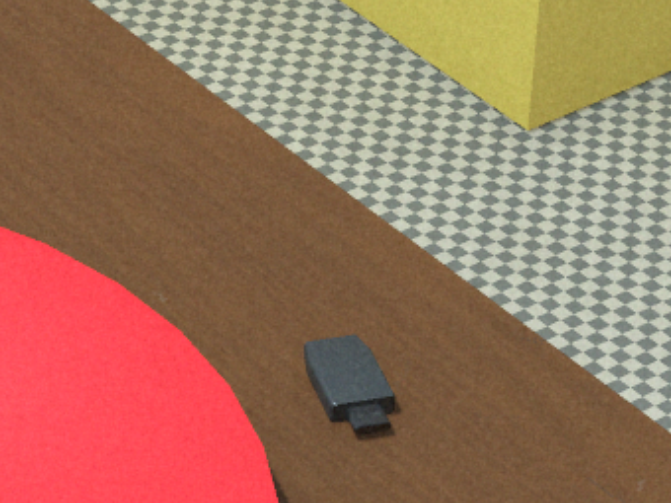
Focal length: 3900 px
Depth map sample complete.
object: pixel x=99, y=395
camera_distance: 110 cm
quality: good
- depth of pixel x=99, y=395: 110 cm
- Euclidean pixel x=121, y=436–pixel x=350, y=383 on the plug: 7.6 cm
